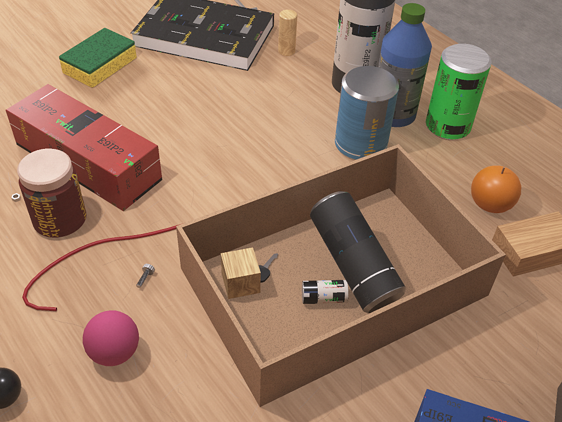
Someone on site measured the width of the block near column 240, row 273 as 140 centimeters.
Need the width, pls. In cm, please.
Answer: 140 centimeters can't be right. It looks like about 4 centimeters.
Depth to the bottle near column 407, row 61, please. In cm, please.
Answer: 93 centimeters.
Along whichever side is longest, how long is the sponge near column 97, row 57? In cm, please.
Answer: About 11 centimeters.
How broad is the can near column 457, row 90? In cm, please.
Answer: It's about 6 centimeters across.
